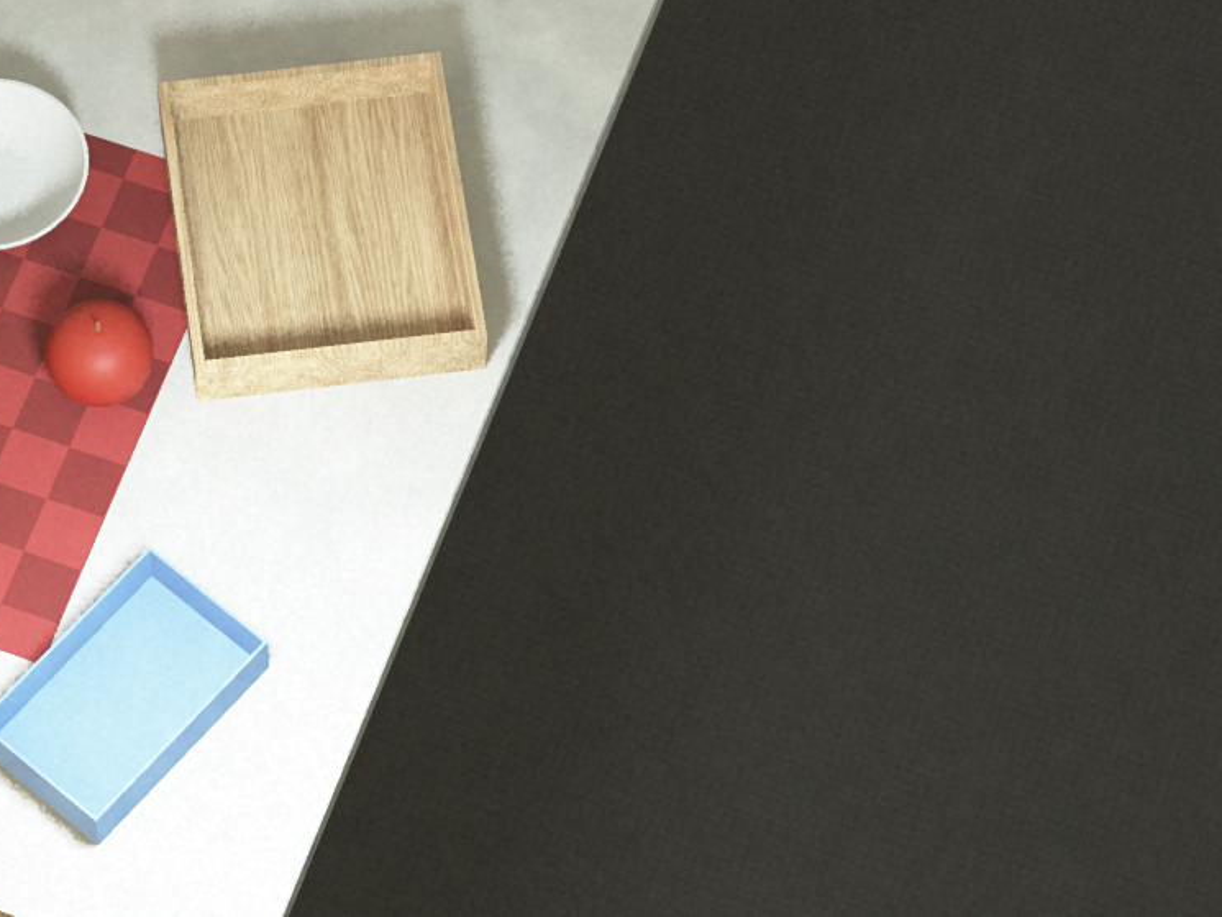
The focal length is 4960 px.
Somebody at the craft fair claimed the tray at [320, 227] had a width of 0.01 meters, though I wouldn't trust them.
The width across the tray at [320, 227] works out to 0.22 meters.
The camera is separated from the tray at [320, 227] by 3.69 meters.
